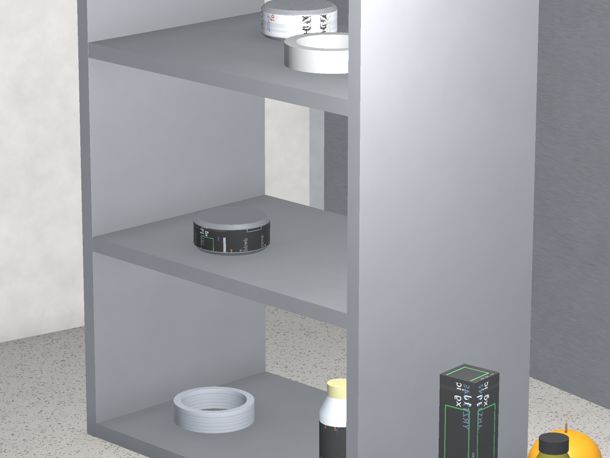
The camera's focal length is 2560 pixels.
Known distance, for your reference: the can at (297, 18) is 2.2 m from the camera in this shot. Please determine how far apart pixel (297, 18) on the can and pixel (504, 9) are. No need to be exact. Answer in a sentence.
Pixel (297, 18) on the can and pixel (504, 9) are 0.2 m apart.
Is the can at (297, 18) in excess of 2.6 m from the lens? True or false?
false
